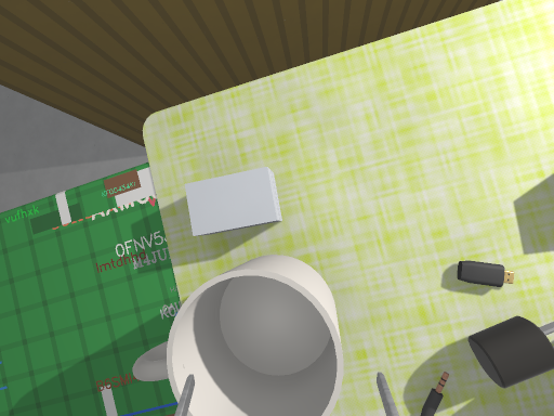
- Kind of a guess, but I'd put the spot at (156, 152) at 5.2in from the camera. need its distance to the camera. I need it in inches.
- 10.1in
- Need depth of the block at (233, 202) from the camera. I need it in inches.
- 8.5in
